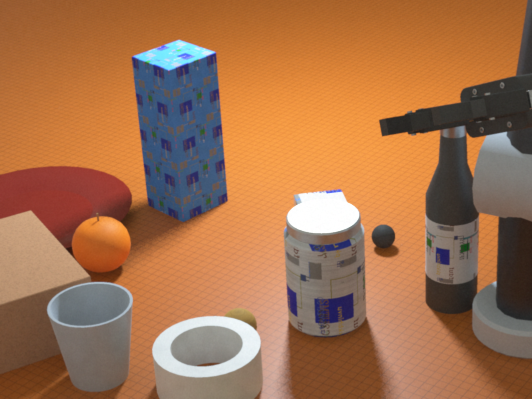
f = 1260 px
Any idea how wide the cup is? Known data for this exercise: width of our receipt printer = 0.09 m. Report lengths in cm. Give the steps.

Distance from the camera ≈ 131.4 cm
Edges: (60, 348), (131, 323)
Span in the image = √((131 - 60)² + (348 - 323)²) = 75 px
Real span = distance from the camera · span in the image / focal length = 131.4 · 75 / 1260 = 7.8 cm
